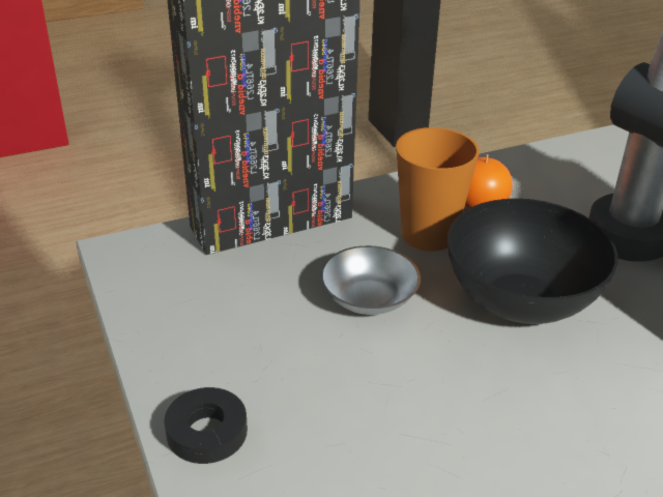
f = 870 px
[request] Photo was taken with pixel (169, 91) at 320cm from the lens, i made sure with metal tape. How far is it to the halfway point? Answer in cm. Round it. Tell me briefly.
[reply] Going by the figure you gave, it's 160cm.
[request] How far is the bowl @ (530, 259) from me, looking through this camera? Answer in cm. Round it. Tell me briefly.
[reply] The distance between the lens and the bowl @ (530, 259) is 95cm.
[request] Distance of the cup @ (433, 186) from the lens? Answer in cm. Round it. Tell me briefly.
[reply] The range from the camera to the cup @ (433, 186) is 92cm.
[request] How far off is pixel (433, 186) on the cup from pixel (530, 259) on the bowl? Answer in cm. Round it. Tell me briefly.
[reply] The straight-line distance between pixel (530, 259) on the bowl and pixel (433, 186) on the cup is 14cm.
